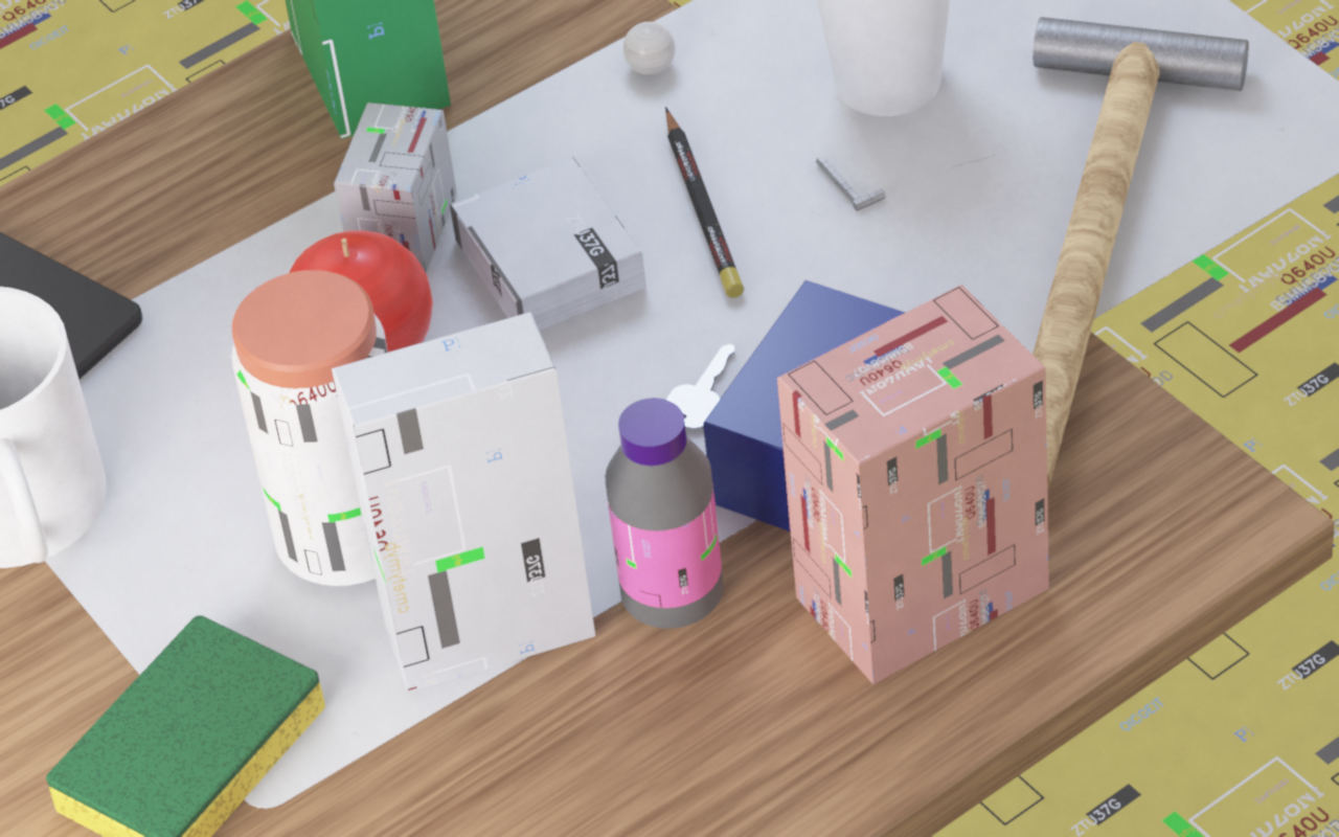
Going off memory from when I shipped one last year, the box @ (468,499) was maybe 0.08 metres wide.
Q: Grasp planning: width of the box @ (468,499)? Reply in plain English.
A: I'd put it at 0.09 metres.
